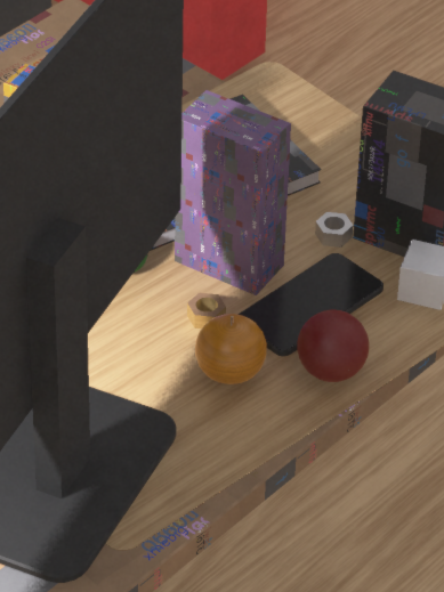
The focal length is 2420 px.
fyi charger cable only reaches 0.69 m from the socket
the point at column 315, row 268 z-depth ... 2.35 m
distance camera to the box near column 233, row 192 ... 2.26 m
